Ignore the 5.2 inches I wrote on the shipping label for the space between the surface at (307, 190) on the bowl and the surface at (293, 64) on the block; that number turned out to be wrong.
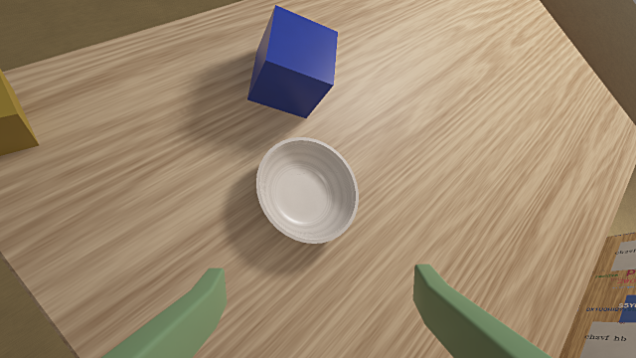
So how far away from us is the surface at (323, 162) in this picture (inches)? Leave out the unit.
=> 12.3
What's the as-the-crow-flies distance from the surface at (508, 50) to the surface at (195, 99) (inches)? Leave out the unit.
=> 19.5
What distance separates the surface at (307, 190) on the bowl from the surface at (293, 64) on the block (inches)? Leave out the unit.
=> 4.2
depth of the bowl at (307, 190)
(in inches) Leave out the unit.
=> 12
